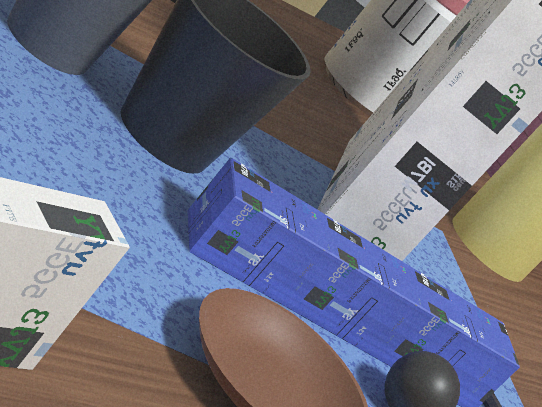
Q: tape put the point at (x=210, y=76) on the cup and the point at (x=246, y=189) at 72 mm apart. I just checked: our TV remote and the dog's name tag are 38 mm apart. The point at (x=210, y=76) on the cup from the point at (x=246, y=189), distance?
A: 72 mm
